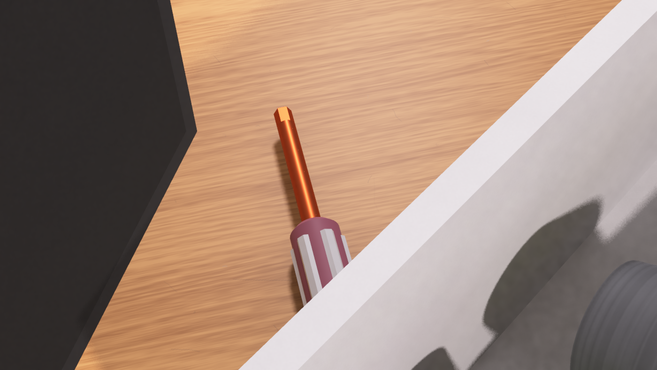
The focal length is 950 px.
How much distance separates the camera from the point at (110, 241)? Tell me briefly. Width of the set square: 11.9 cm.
33.6 cm.
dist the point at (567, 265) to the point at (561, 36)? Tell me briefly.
Straight line: 15.6 cm.
